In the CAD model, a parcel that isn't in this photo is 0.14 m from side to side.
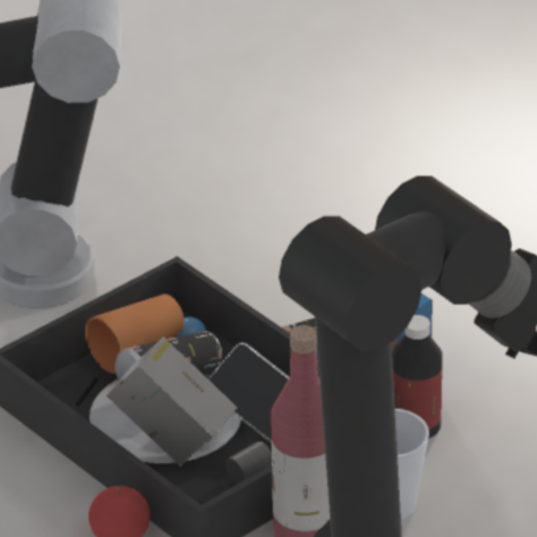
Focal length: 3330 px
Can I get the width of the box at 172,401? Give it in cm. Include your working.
Distance from the camera ≈ 393.7 cm
Endpoints: (133, 365), (210, 438)
Apparent size = √((210 − 133)² + (438 − 365)²) = 106 px
Actual size = distance from the camera × apparent size / focal length = 393.7 × 106 / 3330 = 12.5 cm
